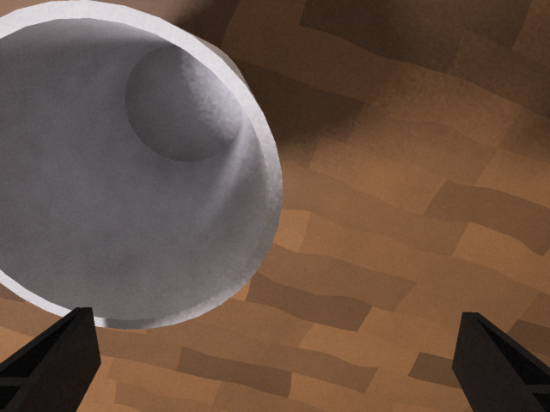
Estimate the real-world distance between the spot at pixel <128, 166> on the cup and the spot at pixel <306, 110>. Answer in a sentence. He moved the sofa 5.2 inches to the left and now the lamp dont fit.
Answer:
The distance from the spot at pixel <128, 166> on the cup to the spot at pixel <306, 110> is 2.9 inches.
